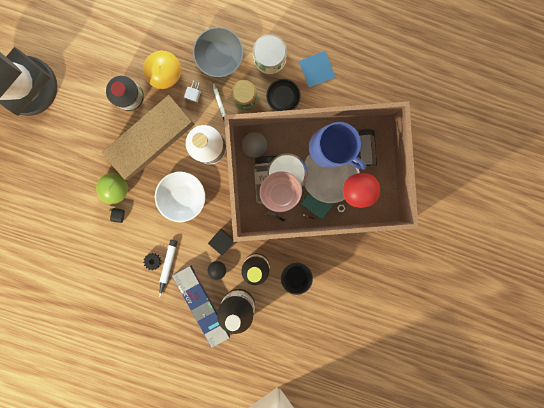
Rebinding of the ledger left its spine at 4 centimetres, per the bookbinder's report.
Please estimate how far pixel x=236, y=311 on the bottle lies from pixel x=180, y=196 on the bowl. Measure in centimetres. 36 centimetres
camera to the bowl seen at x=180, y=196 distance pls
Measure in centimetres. 215 centimetres
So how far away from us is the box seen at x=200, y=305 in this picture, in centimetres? 212 centimetres
